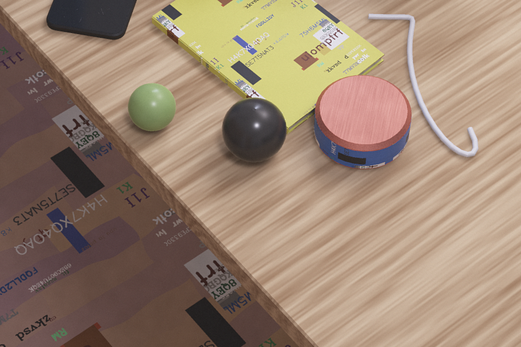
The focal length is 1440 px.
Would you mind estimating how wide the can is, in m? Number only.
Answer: 0.08
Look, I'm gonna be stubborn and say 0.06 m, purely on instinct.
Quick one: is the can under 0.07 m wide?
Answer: No
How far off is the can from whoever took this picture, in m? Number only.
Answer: 1.25
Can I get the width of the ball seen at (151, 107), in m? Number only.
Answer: 0.04
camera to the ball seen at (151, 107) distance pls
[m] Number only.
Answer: 1.25
